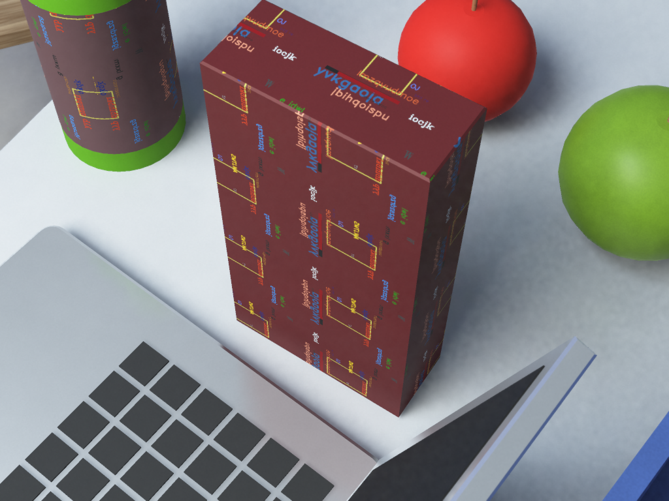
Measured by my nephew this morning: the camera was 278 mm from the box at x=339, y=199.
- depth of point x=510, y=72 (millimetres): 395
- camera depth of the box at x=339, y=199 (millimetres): 278
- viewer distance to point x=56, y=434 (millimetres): 346
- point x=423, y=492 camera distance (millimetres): 228
